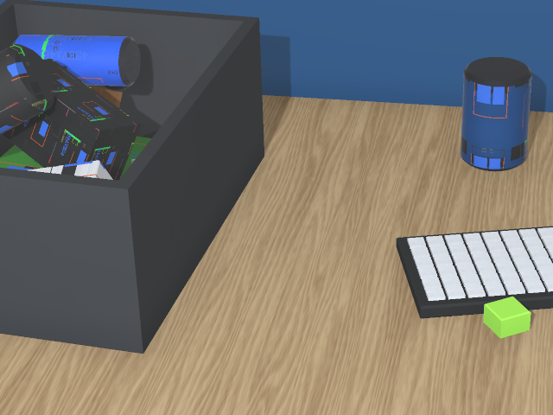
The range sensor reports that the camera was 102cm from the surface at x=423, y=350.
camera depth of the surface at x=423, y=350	102cm.
